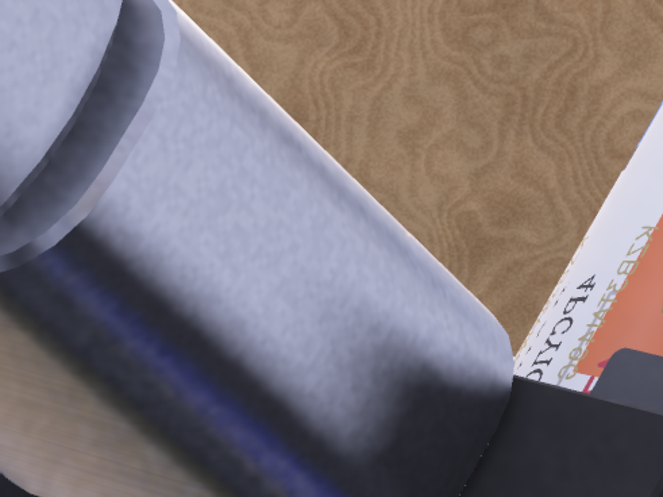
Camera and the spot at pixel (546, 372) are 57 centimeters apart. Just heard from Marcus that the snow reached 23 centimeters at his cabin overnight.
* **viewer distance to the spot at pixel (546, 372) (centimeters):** 57
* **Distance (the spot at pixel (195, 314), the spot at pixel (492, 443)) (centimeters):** 4.7
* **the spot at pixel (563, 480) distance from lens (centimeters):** 48.5
